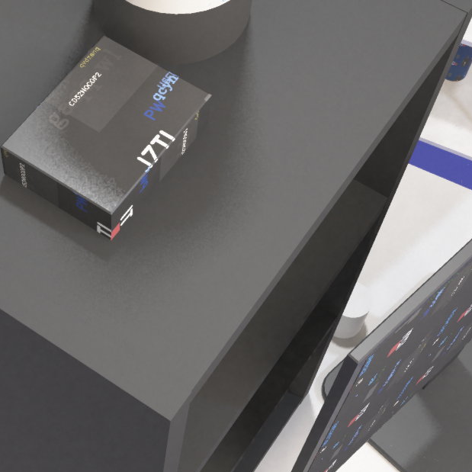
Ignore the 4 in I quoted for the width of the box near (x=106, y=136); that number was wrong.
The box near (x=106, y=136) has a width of 3.6 in.
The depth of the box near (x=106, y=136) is 21 in.
